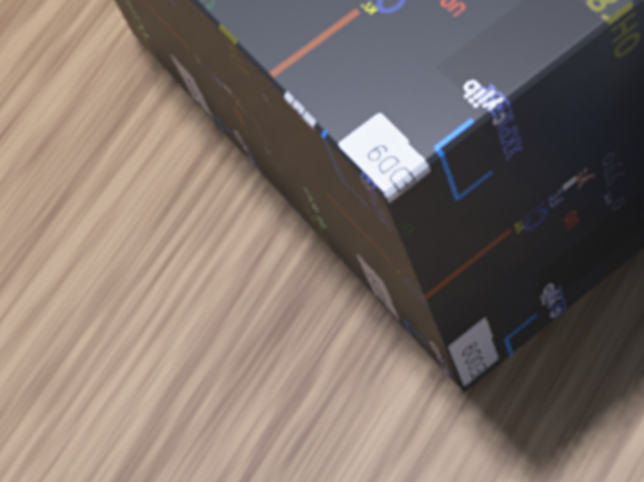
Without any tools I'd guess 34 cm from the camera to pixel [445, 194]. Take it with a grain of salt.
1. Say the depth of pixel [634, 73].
Around 31 cm
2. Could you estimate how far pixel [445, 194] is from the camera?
Around 30 cm
